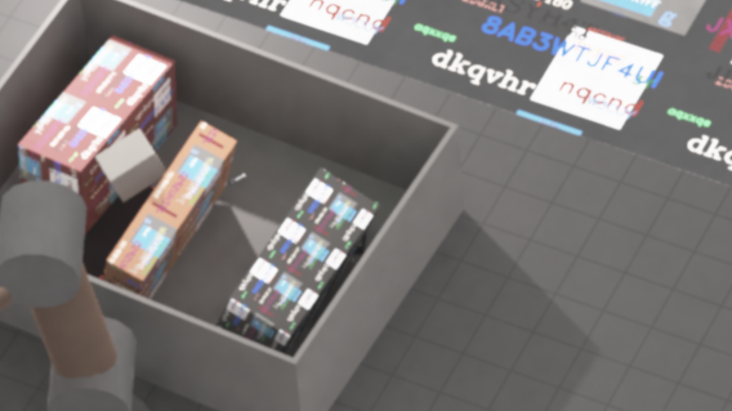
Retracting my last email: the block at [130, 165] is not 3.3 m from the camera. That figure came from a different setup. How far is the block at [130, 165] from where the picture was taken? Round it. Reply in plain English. About 4.4 m from the camera.
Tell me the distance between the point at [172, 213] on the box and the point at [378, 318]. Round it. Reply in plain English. roughly 0.2 m
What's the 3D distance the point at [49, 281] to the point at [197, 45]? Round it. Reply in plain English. Somewhere around 0.5 m.
